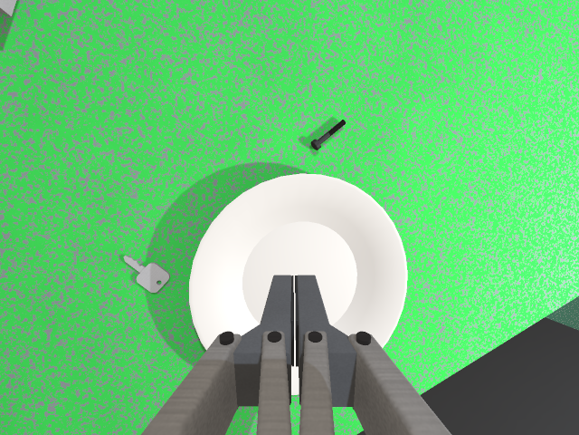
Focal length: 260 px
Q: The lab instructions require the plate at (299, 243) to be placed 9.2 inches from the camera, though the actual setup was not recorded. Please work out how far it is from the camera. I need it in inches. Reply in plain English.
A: 9.4 inches or so.
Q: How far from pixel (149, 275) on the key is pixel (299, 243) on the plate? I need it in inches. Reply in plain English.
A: Around 5.1 inches.
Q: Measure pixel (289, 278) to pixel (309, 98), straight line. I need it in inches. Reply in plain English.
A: About 6.9 inches, straight-line.
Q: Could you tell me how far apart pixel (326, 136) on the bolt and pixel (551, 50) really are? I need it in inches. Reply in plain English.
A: ~11.1 inches
